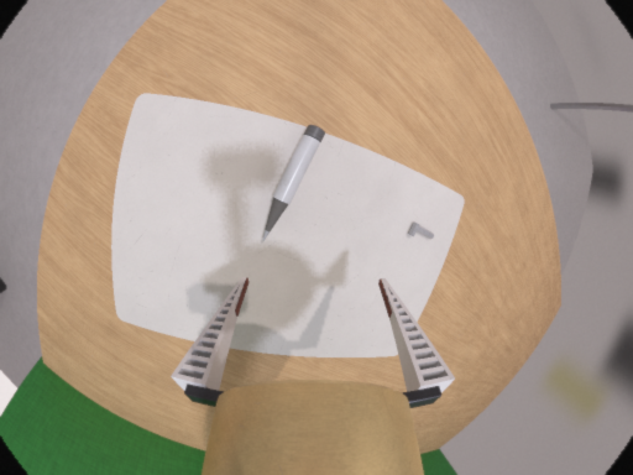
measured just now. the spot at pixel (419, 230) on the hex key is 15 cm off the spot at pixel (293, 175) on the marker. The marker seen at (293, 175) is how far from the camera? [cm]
approx. 18.2 cm

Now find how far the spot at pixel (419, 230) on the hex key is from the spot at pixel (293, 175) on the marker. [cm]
15 cm

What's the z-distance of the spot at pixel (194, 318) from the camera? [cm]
approx. 21.2 cm

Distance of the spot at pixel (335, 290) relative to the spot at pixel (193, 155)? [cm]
approx. 19.2 cm

